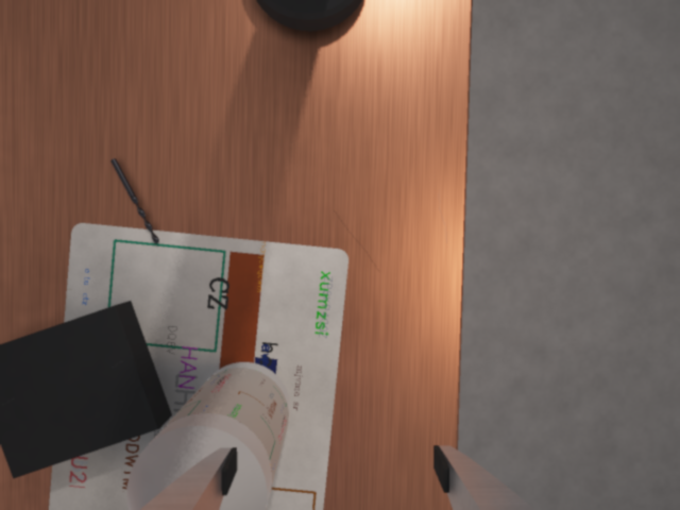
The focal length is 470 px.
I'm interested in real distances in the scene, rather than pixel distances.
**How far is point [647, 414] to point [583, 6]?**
Approximately 39.6 inches.

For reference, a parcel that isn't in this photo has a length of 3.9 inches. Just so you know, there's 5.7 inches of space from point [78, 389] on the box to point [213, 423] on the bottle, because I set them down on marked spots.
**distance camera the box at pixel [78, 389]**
Approximately 12.6 inches.

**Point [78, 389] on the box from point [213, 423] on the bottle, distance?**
5.7 inches.

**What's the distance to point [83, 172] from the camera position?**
Approximately 13.5 inches.

